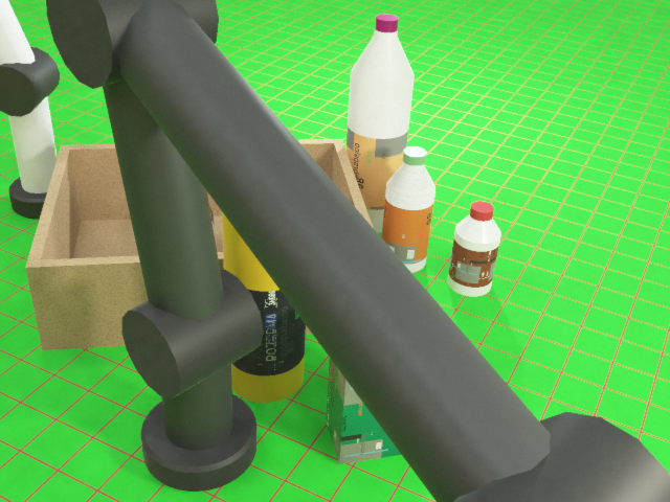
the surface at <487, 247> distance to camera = 103.7 cm
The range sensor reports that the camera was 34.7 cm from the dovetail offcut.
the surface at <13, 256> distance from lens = 110.6 cm
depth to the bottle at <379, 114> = 109.5 cm
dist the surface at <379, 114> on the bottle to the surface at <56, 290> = 47.9 cm
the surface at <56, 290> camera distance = 90.5 cm
